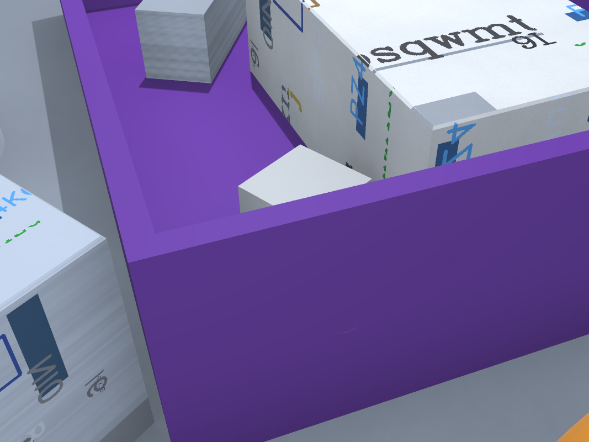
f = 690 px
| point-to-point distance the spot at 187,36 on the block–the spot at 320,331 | 0.193m. |
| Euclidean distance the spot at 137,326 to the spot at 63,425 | 0.06m. |
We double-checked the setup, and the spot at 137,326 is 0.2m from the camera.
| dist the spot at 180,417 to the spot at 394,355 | 0.052m. |
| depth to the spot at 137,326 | 0.2m. |
